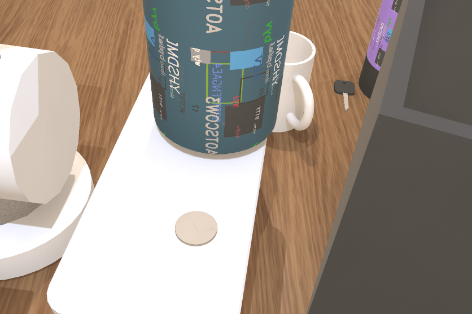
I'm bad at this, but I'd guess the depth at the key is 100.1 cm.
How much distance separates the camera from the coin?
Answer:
22.9 cm.
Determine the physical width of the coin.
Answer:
2 cm.
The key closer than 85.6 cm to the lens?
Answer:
Yes.
